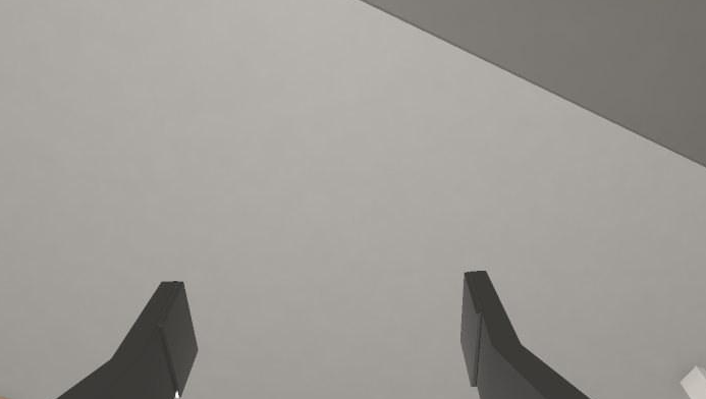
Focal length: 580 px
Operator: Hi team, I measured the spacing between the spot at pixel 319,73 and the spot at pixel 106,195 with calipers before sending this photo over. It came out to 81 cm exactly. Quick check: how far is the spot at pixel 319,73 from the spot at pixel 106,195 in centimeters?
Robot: 81 cm
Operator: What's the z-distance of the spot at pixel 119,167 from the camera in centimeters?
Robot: 186.5 cm
